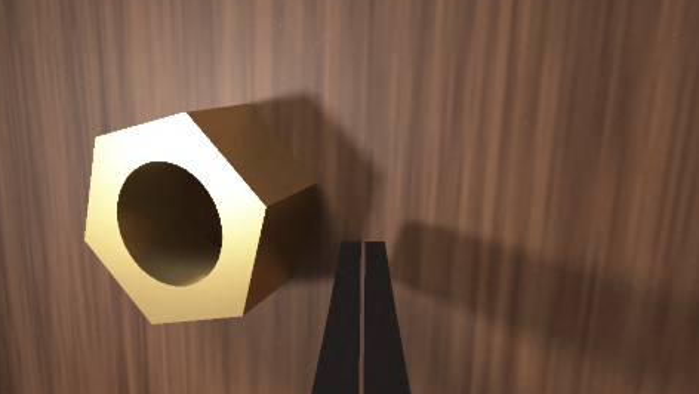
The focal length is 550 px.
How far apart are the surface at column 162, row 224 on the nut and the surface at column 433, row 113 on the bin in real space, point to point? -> 6.3 centimeters.
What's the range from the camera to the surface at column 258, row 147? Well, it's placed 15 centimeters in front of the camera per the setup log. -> 15 centimeters.
